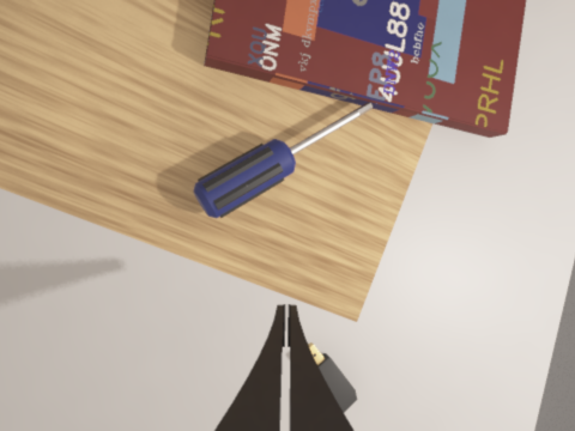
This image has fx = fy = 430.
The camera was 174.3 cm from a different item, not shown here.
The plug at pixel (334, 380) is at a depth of 25.2 cm.
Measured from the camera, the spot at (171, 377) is 23.4 cm away.
